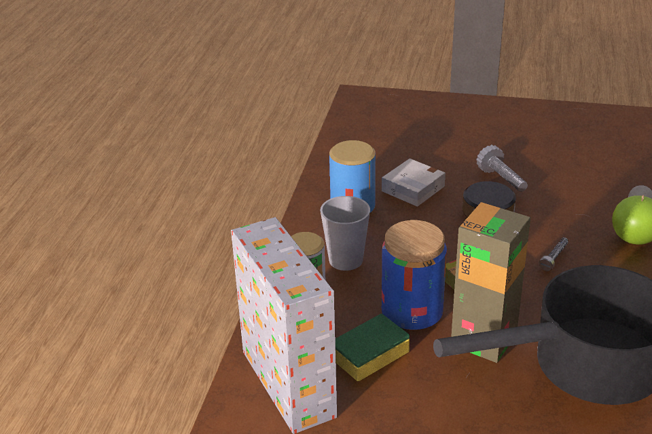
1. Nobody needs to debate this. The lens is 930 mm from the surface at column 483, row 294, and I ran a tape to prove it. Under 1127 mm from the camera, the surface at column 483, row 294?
Yes.
